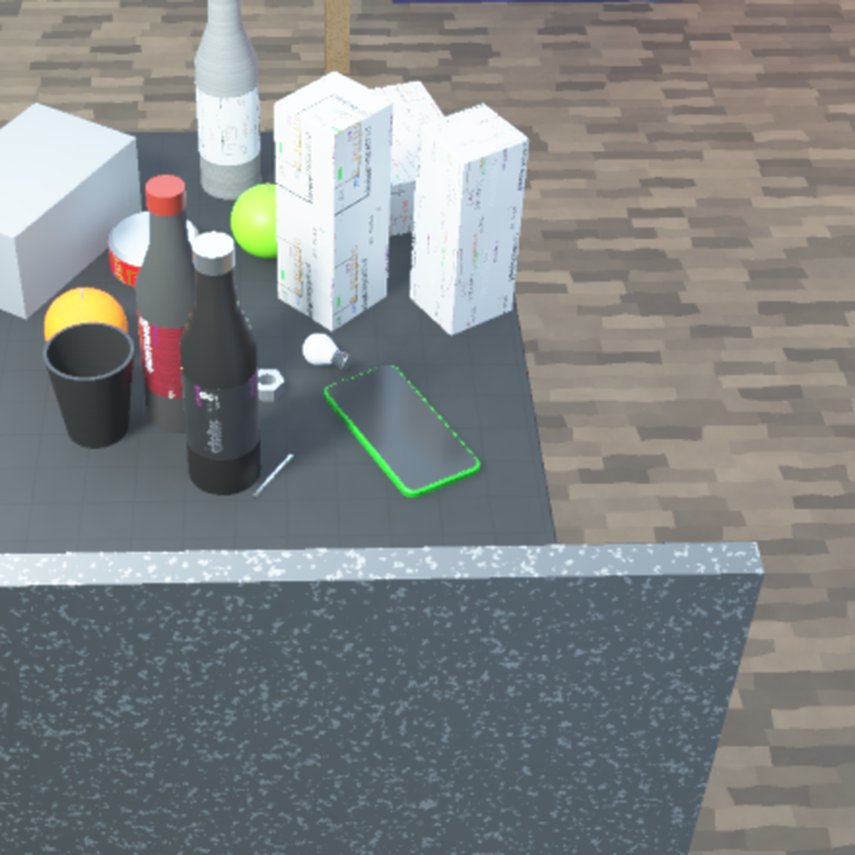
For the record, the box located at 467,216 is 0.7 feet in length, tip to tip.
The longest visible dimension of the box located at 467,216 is 0.7 feet.
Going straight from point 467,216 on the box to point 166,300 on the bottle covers 1 foot.
